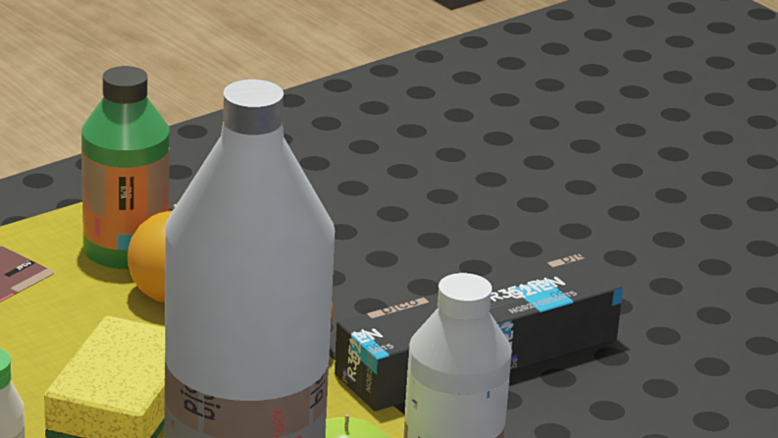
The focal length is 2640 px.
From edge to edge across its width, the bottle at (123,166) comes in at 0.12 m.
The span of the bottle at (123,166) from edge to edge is 0.12 m.
